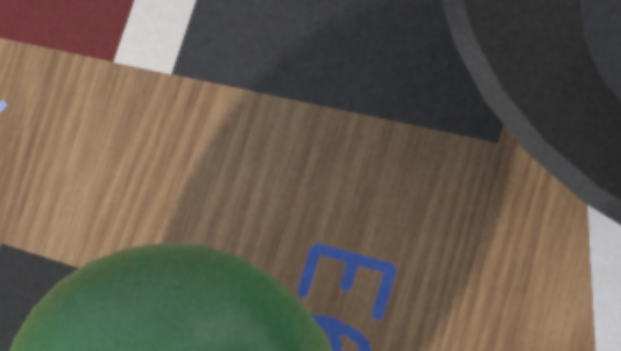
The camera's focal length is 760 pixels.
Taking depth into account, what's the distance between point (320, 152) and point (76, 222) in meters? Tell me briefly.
Approximately 0.056 m.
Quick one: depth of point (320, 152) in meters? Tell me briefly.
Somewhere near 0.164 m.
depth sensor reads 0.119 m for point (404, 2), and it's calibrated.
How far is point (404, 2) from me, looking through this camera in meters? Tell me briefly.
I'll go with the given 0.119 m.
